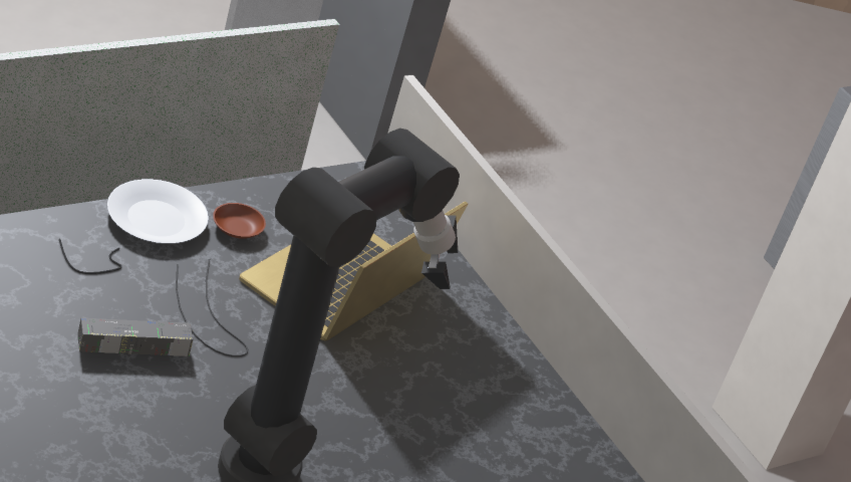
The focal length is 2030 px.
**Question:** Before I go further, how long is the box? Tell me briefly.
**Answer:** Looks like 0.19 meters.

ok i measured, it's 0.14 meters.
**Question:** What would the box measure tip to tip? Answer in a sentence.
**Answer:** It's 0.14 meters long.

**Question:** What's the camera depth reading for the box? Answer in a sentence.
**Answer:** That's 2.48 meters.

